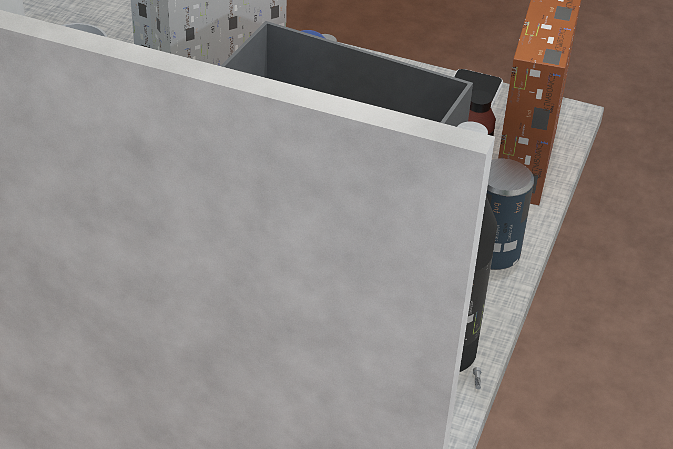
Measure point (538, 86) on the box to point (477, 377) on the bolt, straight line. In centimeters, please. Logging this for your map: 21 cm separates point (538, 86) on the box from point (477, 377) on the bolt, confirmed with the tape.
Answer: 21cm.
